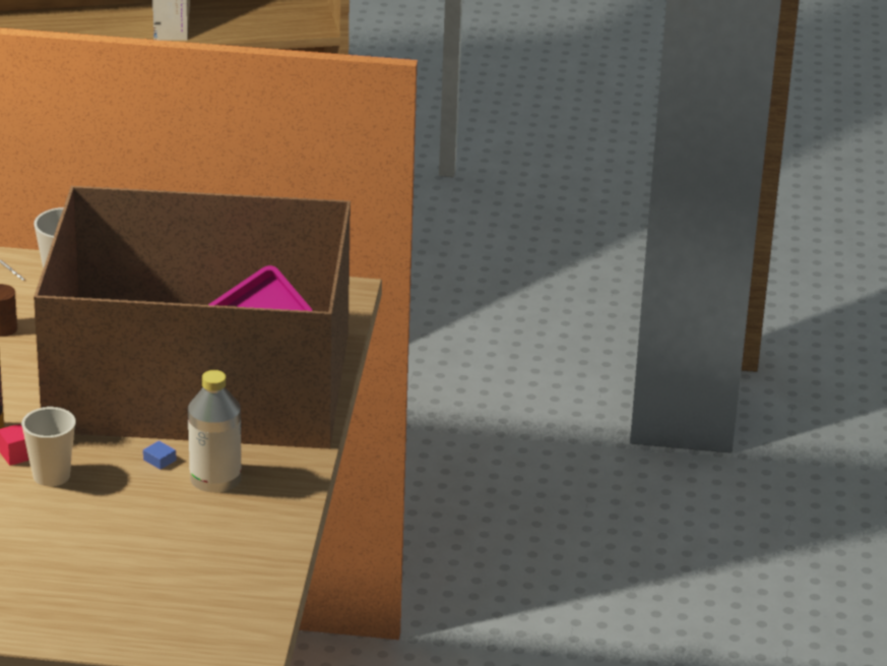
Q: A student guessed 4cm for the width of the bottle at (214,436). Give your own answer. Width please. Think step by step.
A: Depth ~ 374.4 cm
Opposite edges: (189, 431), (240, 431)
Apparent size = 240 - 189 = 51 px
Focal length ~ 2820 px
True size = depth * apparent size / focal length = 374.4 * 51 / 2820 = 6.8 cm
